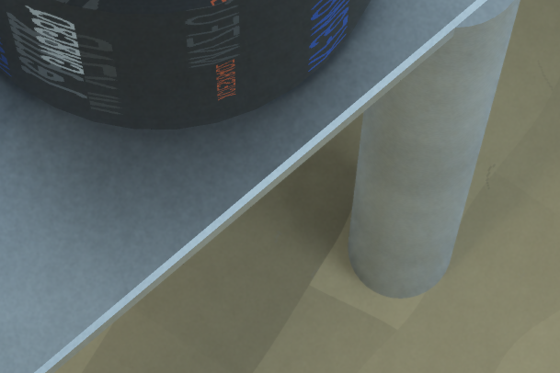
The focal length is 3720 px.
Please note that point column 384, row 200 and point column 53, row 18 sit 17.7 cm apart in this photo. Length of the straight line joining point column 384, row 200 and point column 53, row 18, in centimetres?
17.7
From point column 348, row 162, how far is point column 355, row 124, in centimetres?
0.7
